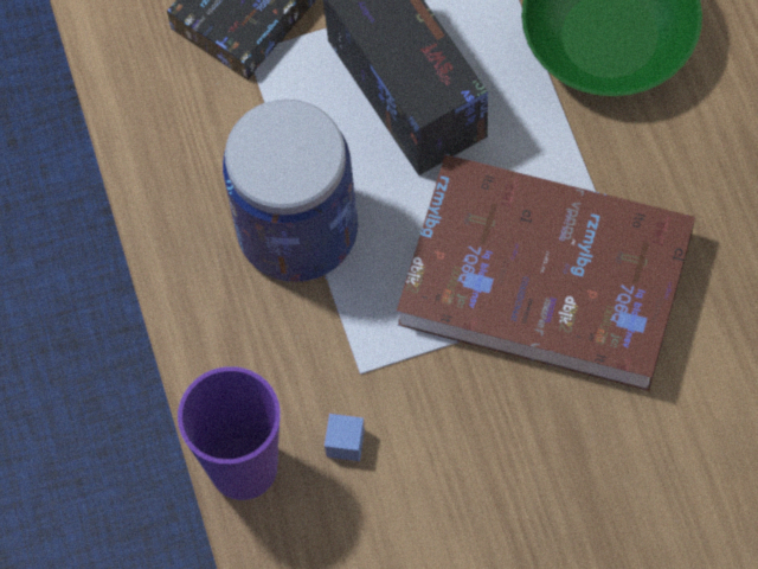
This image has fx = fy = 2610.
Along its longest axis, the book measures 0.18 m.
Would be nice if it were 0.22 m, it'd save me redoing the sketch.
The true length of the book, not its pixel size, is 0.18 m.
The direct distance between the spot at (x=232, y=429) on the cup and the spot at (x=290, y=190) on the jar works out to 0.18 m.
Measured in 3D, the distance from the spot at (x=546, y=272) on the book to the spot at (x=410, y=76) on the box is 0.17 m.
